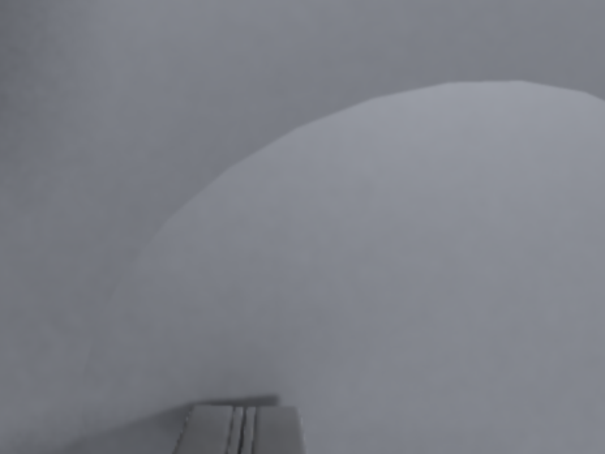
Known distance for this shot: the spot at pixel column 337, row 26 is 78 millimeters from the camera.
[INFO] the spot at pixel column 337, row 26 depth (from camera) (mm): 78
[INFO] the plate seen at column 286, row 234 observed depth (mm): 99
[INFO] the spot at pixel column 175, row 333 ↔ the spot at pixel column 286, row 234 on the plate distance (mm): 29
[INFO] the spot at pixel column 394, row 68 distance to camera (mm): 86
